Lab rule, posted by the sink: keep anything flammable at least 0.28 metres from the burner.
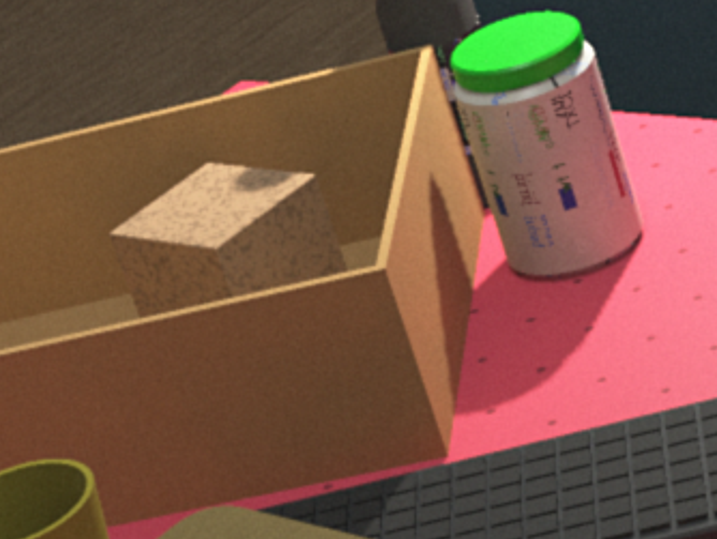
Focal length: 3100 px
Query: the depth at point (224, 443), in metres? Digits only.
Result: 1.71
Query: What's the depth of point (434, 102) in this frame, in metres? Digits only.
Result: 1.89
